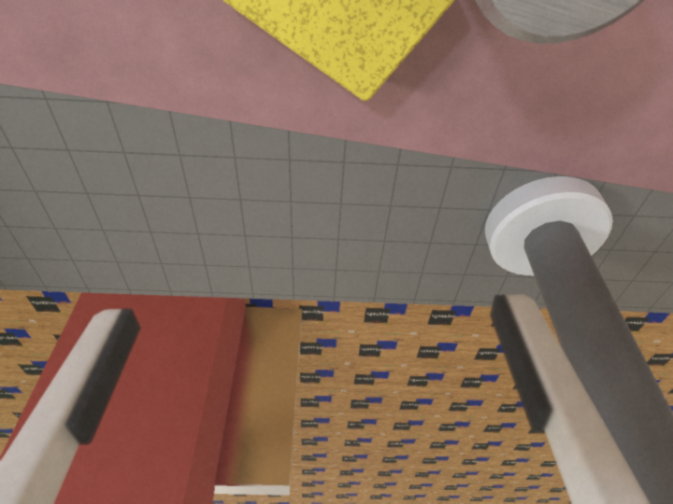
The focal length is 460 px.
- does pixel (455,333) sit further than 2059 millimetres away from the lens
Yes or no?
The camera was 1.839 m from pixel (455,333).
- No.
